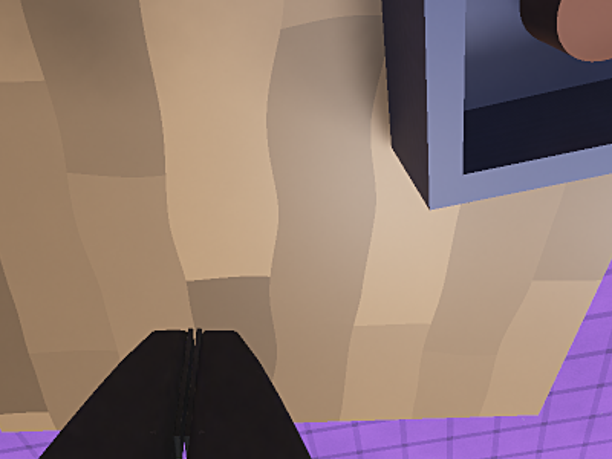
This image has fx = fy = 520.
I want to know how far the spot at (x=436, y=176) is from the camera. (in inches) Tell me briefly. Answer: I'd say 5.1 in.
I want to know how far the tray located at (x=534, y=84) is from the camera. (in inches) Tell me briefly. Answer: The tray located at (x=534, y=84) sits about 6.3 in away.
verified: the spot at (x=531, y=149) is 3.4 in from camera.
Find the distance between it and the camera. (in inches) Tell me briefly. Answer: Based on your figure, 3.4 in.
